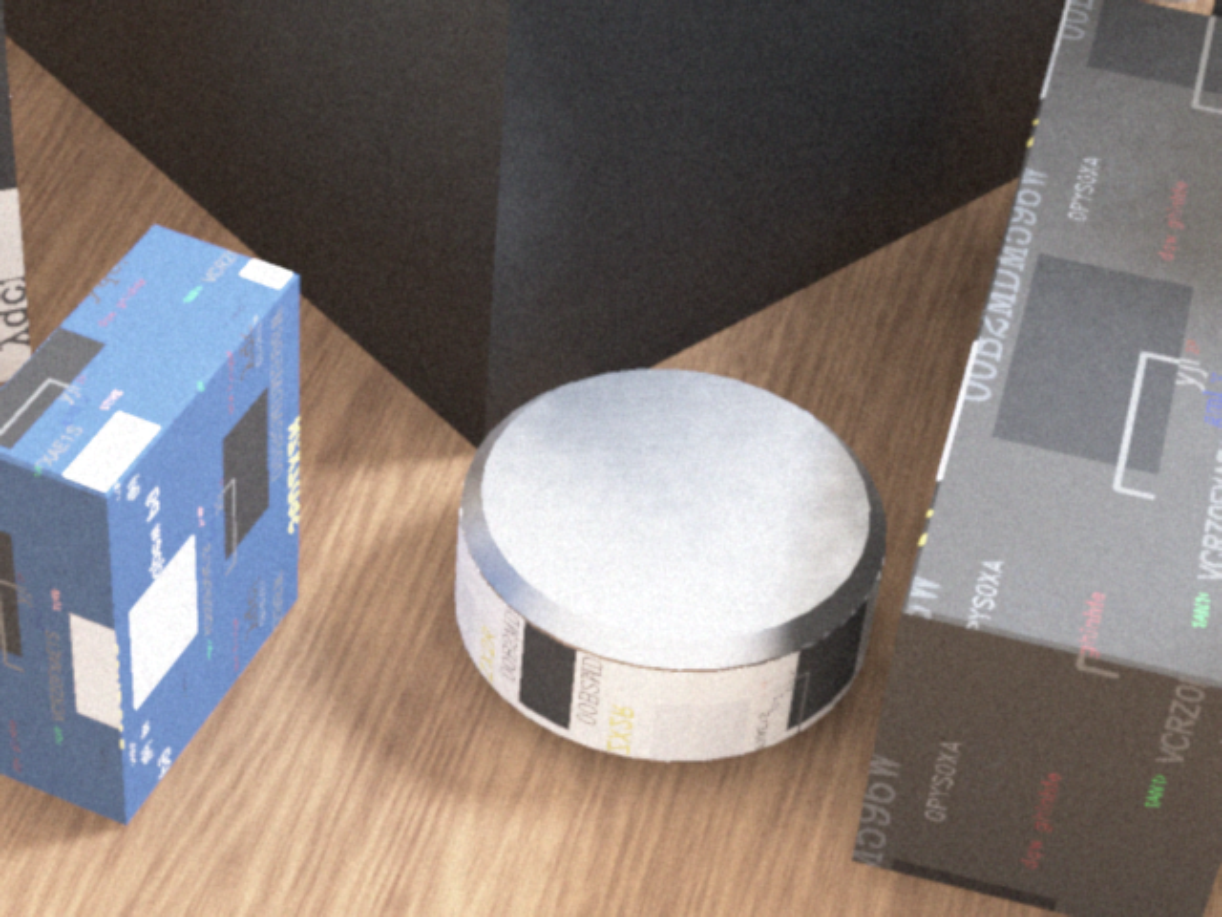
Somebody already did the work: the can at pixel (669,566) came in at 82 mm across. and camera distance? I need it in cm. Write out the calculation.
Physical size = 8.2 cm (from the question)
Opposite edges: (460, 543), (877, 589)
Size in pixels = sqrt((877 - 460)**2 + (589 - 543)**2) = 420 px
Focal length ~ 2970 px
Distance = focal length * physical size / size in pixels = 2970 * 8.2 / 420 = 58.0 cm
